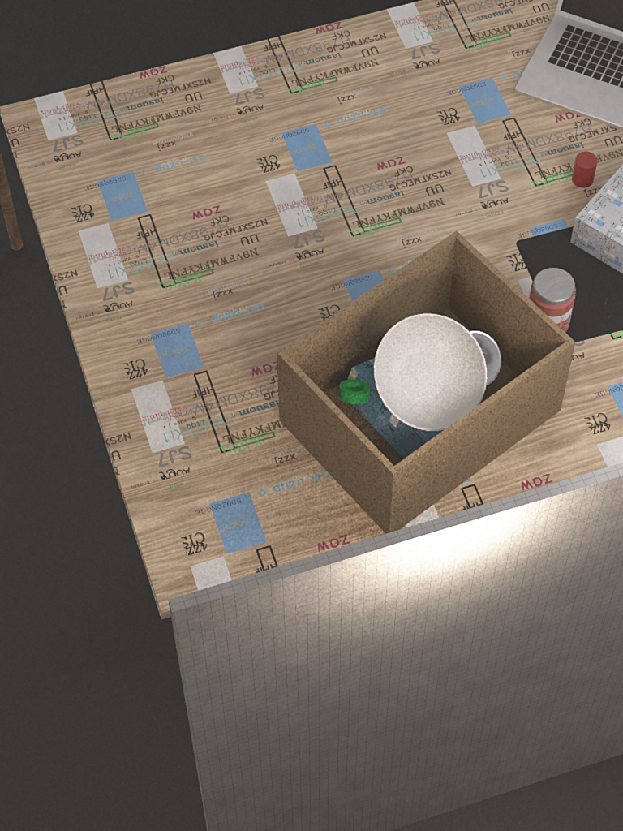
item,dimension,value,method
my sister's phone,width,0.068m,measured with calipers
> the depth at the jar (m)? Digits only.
3.18
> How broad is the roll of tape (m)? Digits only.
0.05
